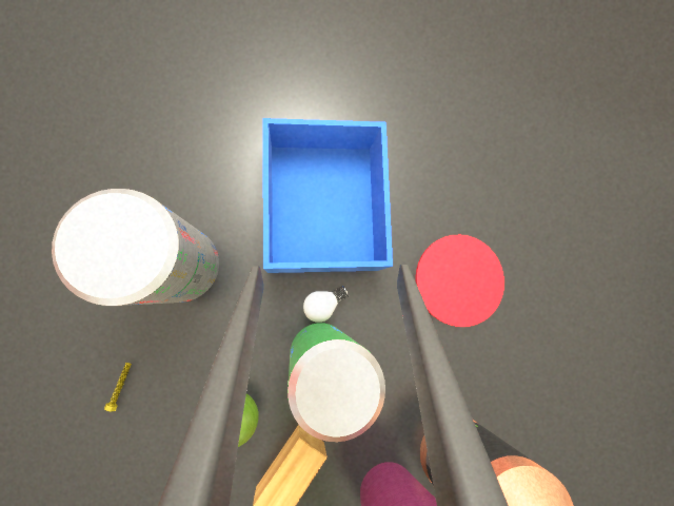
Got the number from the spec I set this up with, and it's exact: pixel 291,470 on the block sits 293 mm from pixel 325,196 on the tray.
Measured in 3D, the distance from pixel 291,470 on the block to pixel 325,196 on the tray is 293 mm.
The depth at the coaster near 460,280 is 433 mm.
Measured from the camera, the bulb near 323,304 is 382 mm away.
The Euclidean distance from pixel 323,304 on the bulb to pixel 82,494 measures 311 mm.
